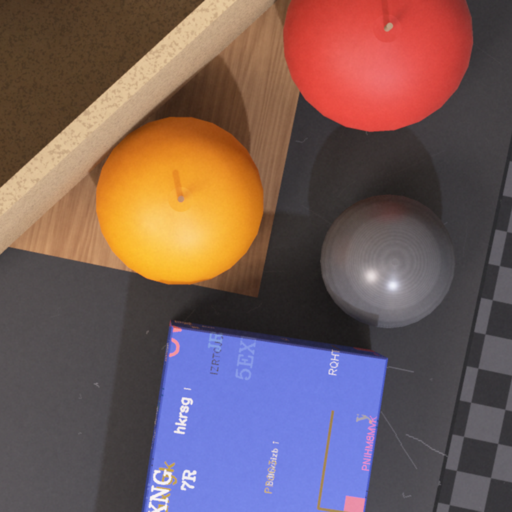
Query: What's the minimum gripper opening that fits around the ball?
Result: 5.6cm
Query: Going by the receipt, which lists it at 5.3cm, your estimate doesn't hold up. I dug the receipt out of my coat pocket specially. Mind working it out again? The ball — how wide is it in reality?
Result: 5.3cm
